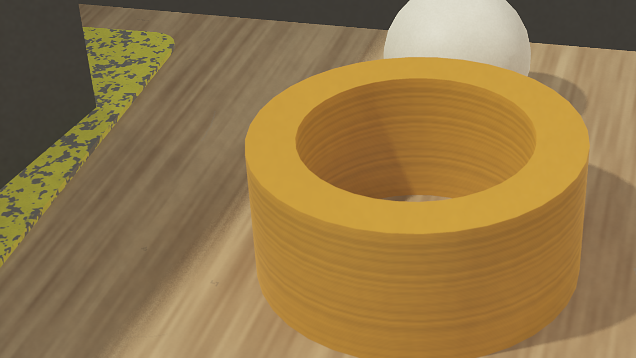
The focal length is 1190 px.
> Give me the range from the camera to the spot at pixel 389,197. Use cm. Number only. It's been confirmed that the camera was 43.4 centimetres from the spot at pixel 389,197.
43.4
